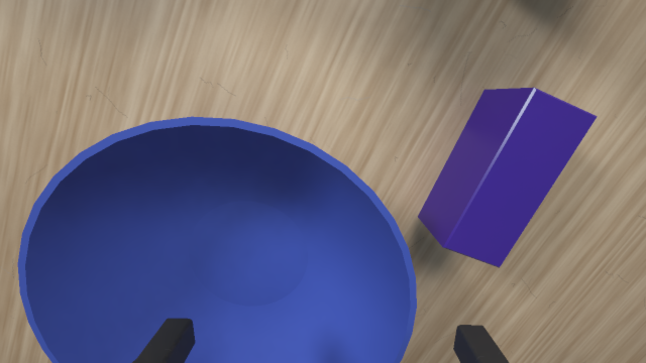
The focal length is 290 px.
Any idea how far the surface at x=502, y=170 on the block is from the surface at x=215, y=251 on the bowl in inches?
Roughly 6.3in in a straight line.

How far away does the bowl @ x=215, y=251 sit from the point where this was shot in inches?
The camera is 6.9in from the bowl @ x=215, y=251.

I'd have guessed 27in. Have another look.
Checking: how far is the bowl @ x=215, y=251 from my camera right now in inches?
It's 6.9in away.

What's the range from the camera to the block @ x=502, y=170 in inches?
Approximately 5in.

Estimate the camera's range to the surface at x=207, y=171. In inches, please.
5.9in.

